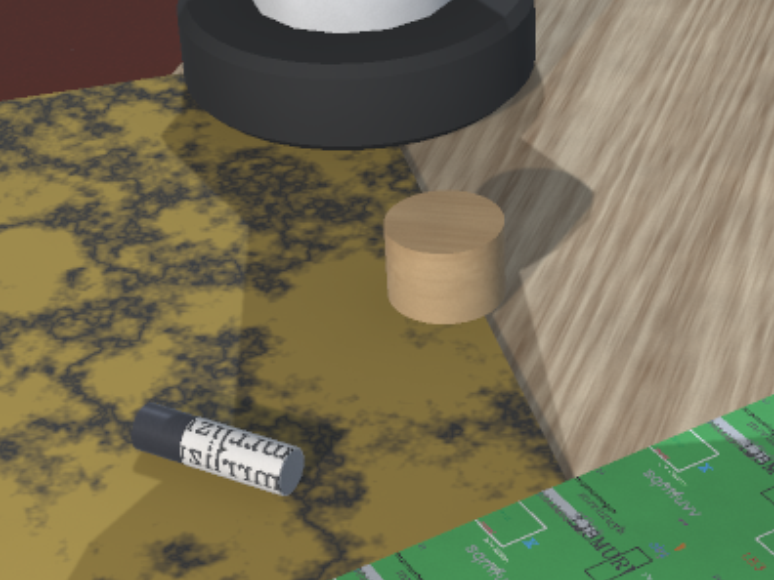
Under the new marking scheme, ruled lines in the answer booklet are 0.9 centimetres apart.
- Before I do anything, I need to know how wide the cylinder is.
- I'd put it at 3.7 centimetres.
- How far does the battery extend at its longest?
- 5.2 centimetres, roughly.
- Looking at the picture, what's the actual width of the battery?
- Something like 1.3 centimetres.
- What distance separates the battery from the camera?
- That's 57.7 centimetres.
